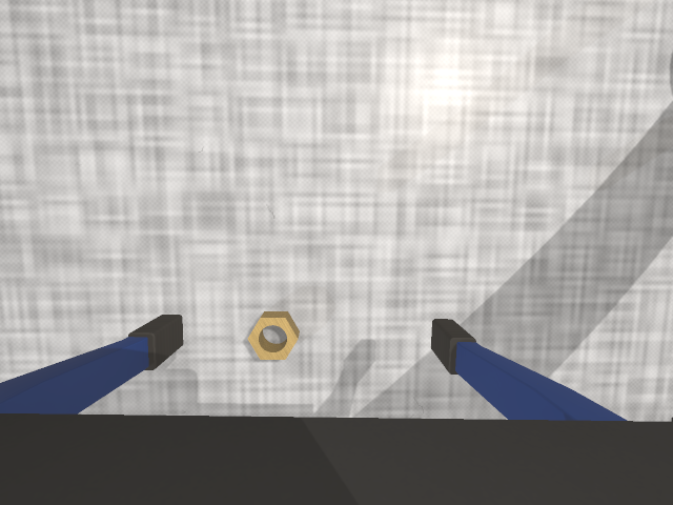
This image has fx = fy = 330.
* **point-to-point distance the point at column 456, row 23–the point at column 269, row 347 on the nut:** 22.1 centimetres
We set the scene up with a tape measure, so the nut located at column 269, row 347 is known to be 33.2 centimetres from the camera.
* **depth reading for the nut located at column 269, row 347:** 33.2 centimetres
